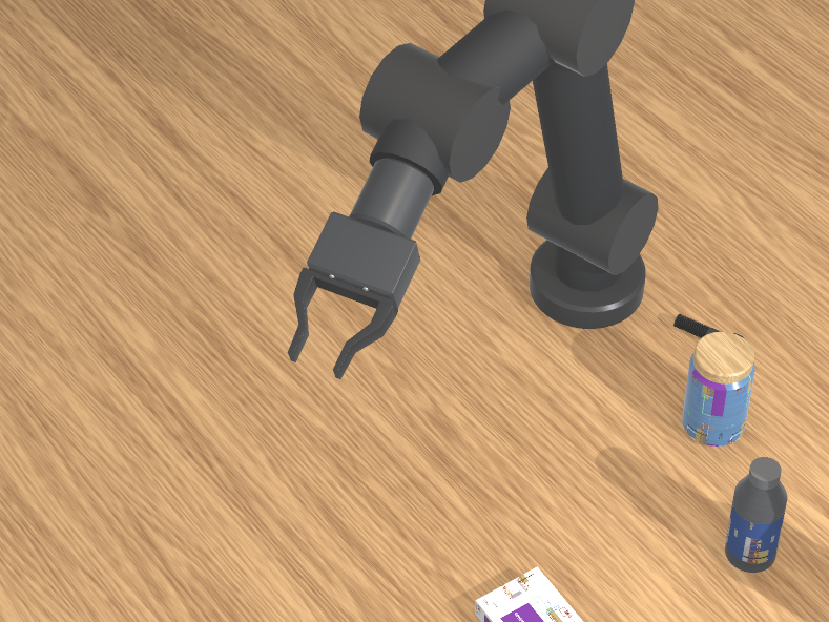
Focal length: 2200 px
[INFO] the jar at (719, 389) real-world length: 0.12m.
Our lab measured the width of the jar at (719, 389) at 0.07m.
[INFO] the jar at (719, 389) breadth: 0.07m.
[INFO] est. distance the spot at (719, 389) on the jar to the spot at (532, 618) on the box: 0.33m.
